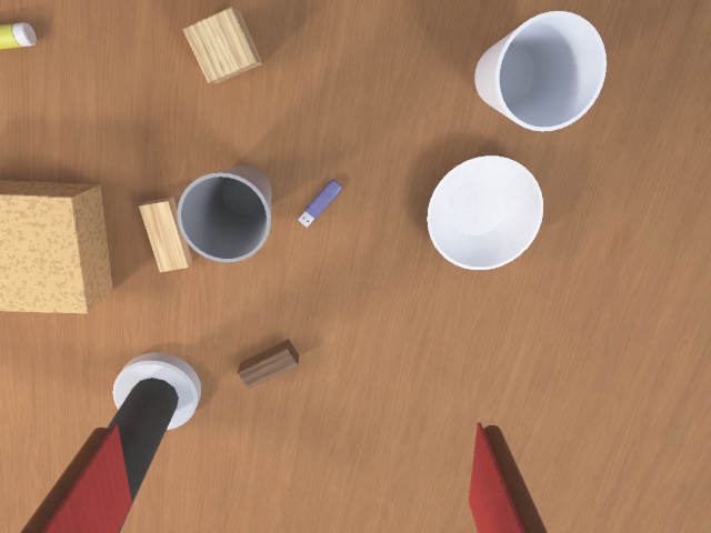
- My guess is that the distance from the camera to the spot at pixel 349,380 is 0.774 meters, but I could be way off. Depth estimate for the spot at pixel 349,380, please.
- 0.571 meters.
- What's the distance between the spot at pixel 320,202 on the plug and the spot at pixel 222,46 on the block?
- 0.162 meters.
